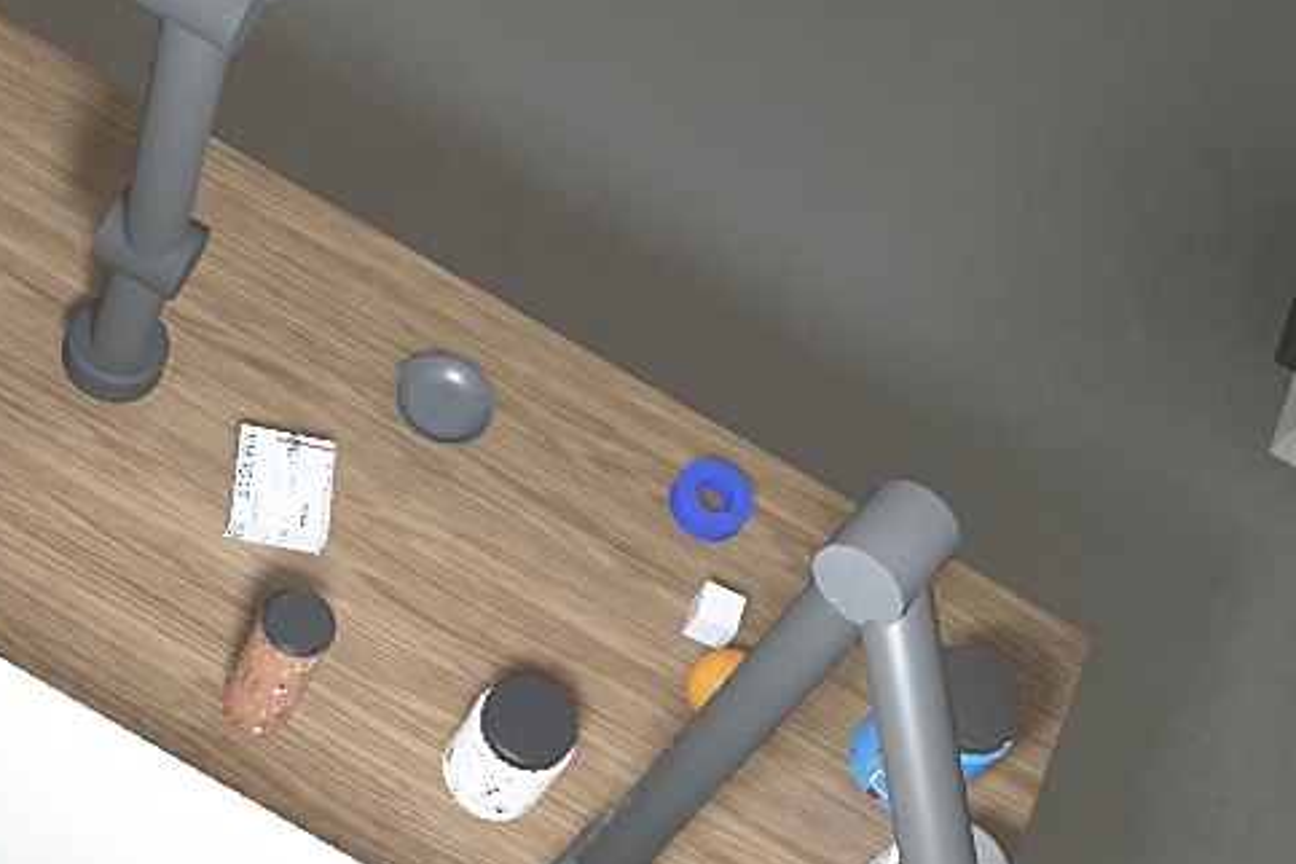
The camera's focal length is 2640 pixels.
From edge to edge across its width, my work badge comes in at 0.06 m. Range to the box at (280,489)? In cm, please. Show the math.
True span ~ 7.4 cm
Edges: (230, 480), (328, 497)
Span in the image = sqrt((328 - 230)**2 + (497 - 480)**2) = 99 px
Distance from the camera = focal length * true span / span in the image = 2640 * 7.4 / 99 = 197.3 cm
